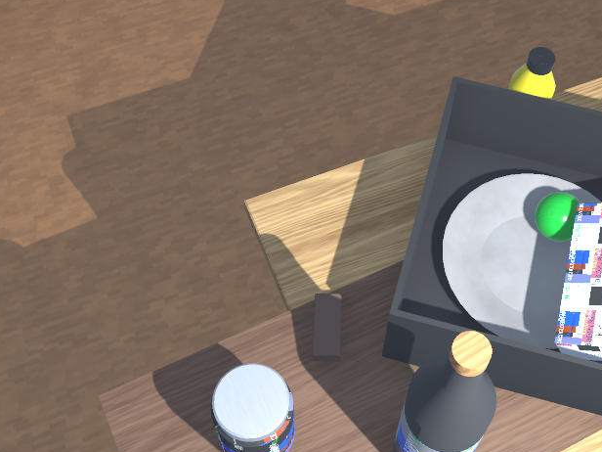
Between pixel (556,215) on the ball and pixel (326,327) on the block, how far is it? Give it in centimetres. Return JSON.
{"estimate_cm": 28.4}
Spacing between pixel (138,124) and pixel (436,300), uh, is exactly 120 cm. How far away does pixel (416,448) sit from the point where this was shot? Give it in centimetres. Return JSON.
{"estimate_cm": 78.8}
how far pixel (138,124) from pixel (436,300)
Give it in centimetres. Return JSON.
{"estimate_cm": 120}
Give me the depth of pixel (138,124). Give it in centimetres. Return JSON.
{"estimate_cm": 202.6}
